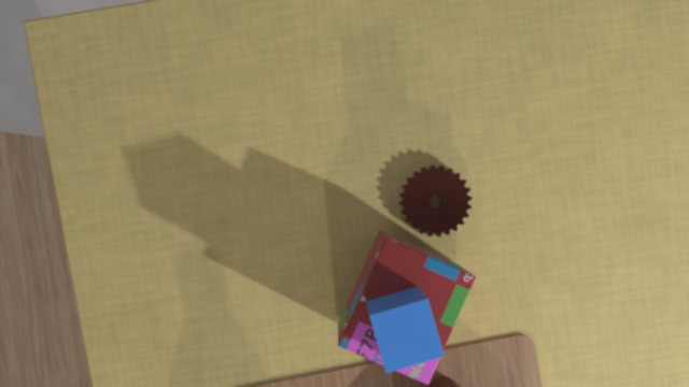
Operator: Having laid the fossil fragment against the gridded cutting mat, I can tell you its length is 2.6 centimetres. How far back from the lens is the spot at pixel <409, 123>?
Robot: ~41.1 centimetres
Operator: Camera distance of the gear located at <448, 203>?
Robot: ~40.2 centimetres
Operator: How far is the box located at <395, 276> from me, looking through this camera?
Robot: ~35.7 centimetres
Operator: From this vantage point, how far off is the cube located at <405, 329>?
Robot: ~32.1 centimetres
